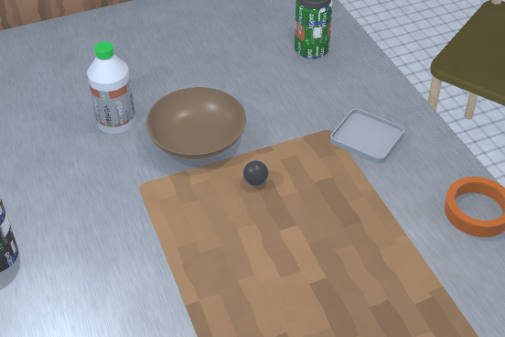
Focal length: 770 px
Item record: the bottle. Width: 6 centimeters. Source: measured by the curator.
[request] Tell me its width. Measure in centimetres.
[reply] 6 centimeters.
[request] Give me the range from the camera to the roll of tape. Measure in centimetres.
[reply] Approx. 105 centimeters.
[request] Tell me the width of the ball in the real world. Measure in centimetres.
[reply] Approx. 4 centimeters.
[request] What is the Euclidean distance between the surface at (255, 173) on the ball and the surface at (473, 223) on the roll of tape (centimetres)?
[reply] Approx. 31 centimeters.
